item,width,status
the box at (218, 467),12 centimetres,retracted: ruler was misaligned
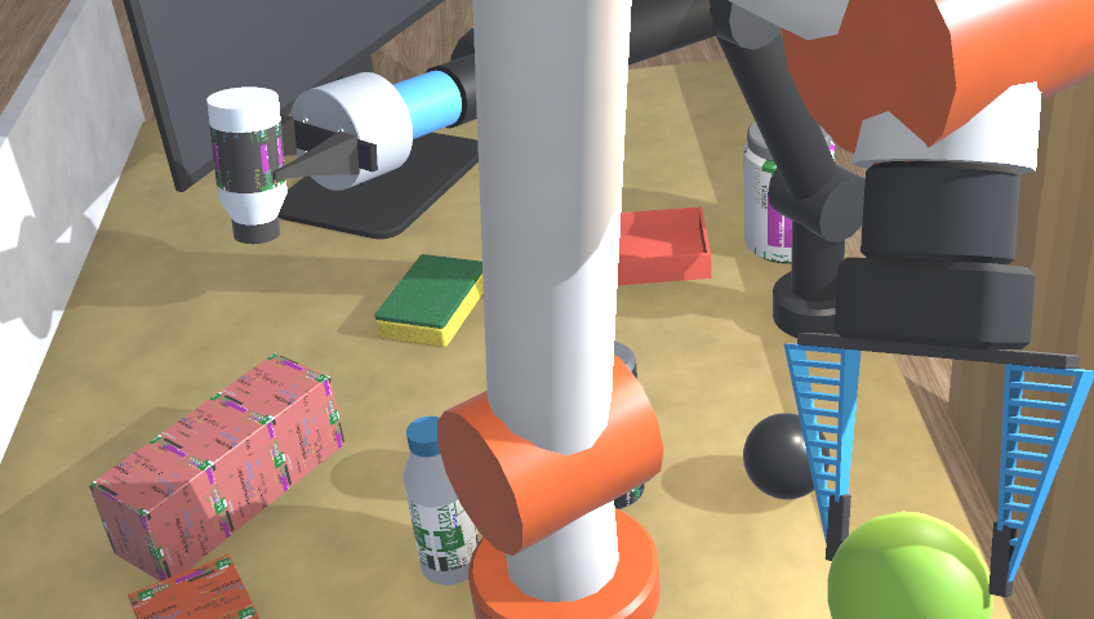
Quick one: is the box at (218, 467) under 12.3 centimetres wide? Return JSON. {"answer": true}
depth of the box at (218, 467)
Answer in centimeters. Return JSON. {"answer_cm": 106.6}
